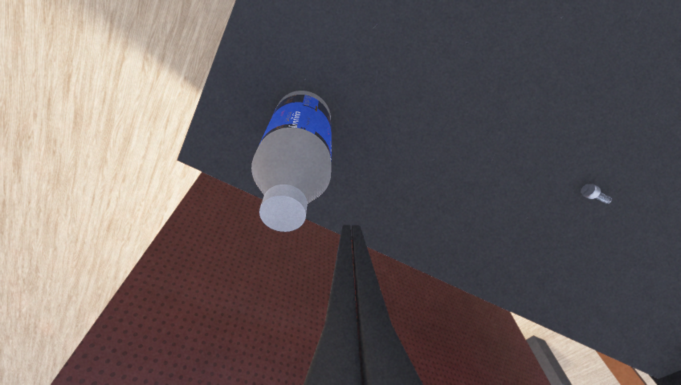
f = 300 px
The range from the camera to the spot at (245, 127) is 34.1 centimetres.
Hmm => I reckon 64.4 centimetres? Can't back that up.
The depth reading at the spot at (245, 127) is 34.1 centimetres.
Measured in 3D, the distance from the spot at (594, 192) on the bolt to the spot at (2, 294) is 263.3 centimetres.
